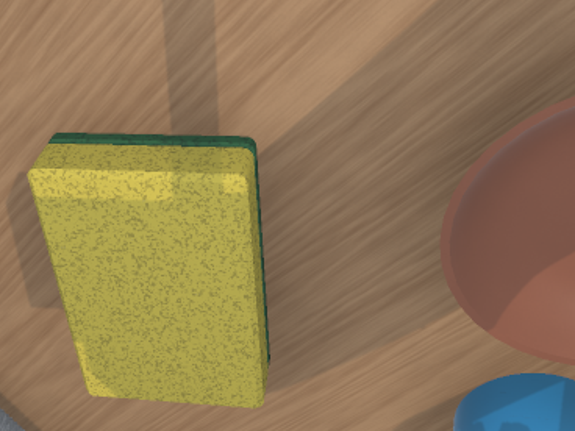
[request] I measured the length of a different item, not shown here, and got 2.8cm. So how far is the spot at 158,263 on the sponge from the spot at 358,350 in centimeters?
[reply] Looks like 9.6cm.
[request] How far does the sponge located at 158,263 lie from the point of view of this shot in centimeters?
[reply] The camera is 24.8cm from the sponge located at 158,263.
